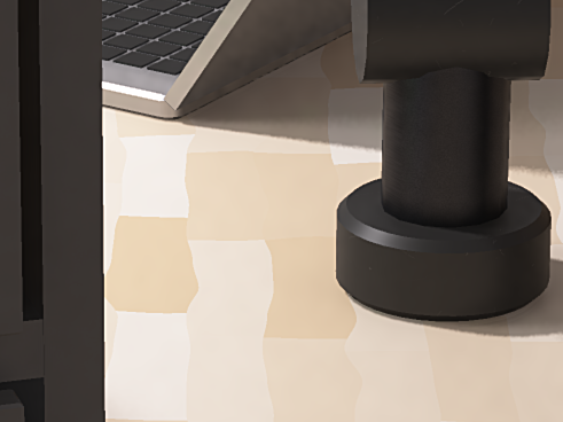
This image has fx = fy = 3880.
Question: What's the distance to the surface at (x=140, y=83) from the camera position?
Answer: 1.8 meters

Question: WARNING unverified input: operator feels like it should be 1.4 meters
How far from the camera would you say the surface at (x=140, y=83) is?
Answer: 1.8 meters

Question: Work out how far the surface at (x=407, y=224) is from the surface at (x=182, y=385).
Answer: 0.13 meters

